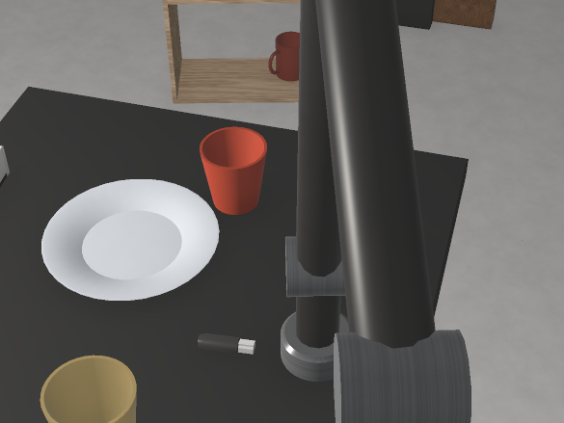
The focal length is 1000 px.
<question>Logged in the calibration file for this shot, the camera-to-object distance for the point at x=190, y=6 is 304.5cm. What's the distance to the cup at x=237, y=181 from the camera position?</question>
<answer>The camera is 107.7cm from the cup at x=237, y=181.</answer>
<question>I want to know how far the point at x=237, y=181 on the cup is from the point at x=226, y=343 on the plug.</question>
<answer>It comes to 19.4cm.</answer>
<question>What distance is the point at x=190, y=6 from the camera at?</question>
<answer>304.5cm.</answer>
